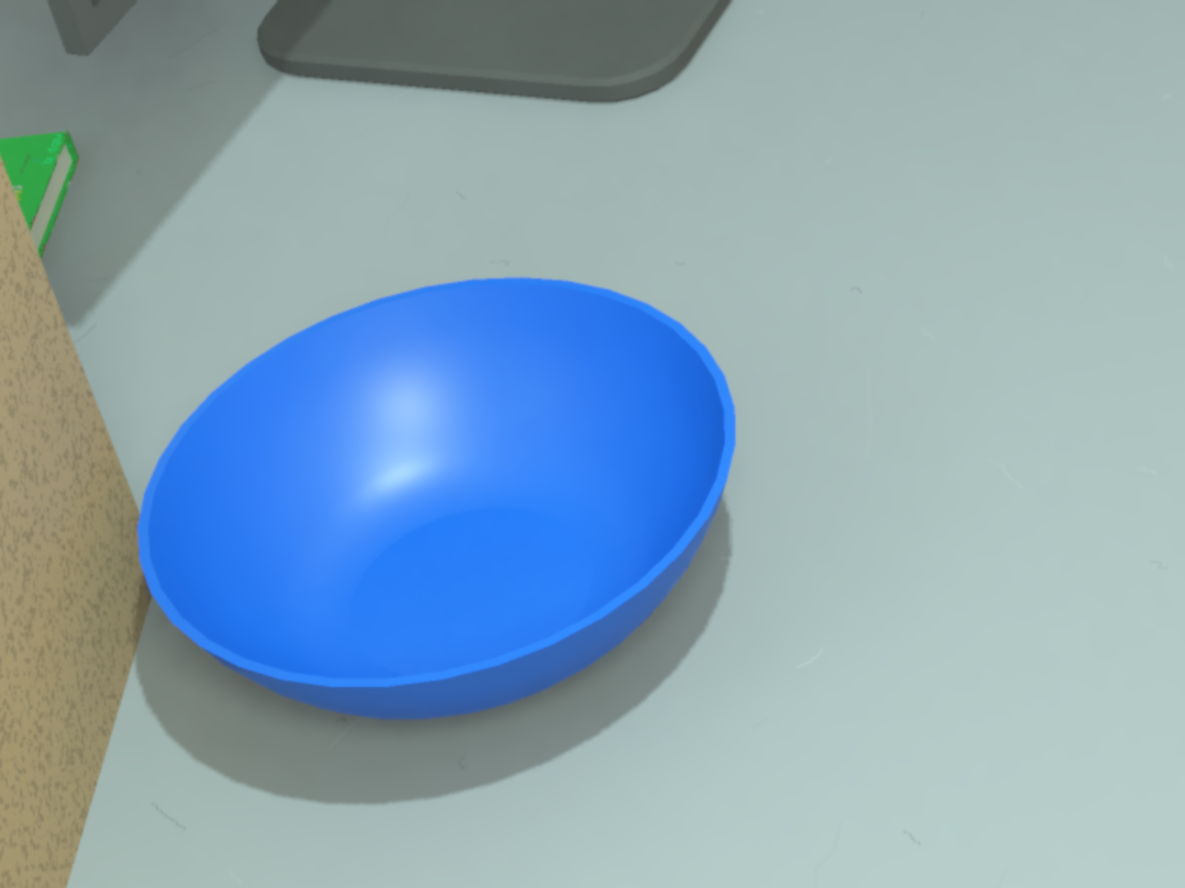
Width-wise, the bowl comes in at 16.5 centimeters.
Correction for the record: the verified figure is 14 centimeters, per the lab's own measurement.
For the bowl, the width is 14 centimeters.
